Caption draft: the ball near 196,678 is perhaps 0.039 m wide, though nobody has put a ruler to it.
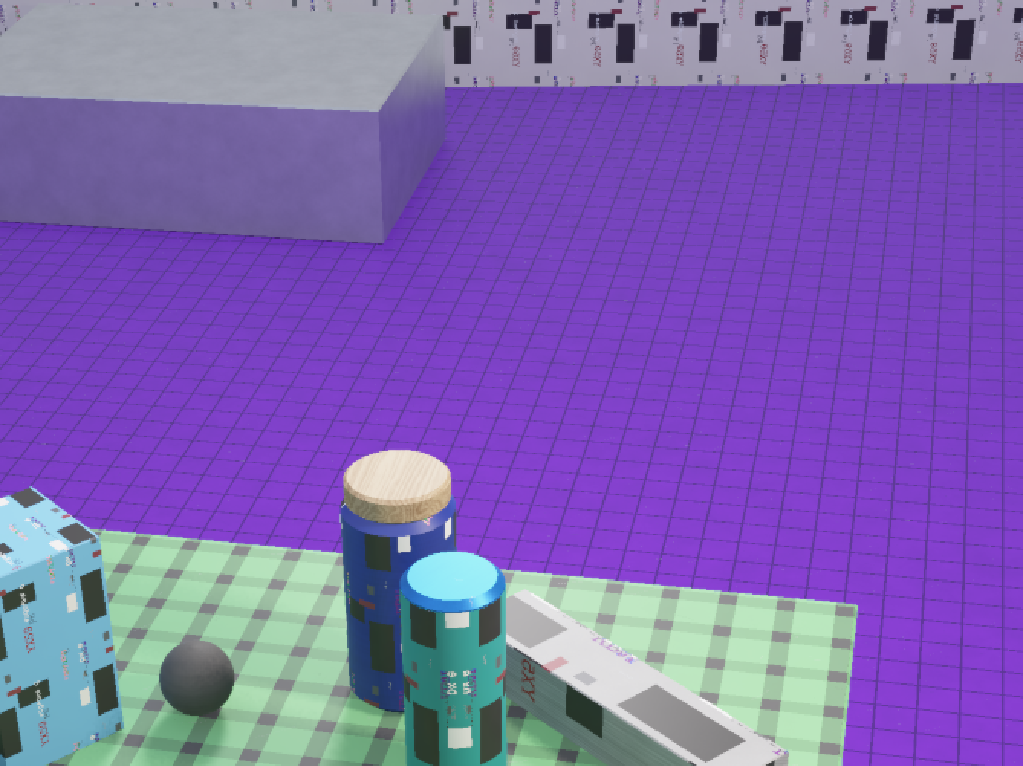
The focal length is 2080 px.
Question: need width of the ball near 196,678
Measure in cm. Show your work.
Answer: Depth ≈ 116.2 cm
Edge pixels: (159, 678), (234, 678)
Apparent size = 234 - 159 = 75 px
Actual size = depth × apparent size / focal length = 116.2 × 75 / 2080 = 4.2 cm
